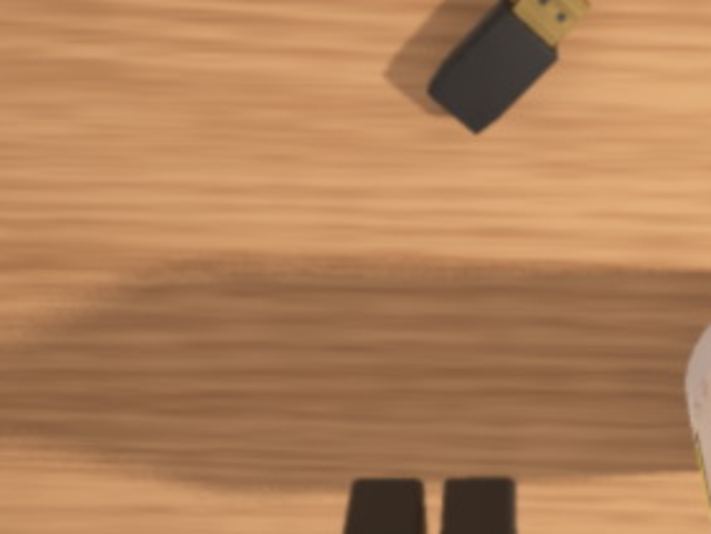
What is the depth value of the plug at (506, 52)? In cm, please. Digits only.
21.1

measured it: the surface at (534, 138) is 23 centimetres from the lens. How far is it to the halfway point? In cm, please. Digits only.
11.5

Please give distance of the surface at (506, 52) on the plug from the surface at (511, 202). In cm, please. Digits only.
4.3

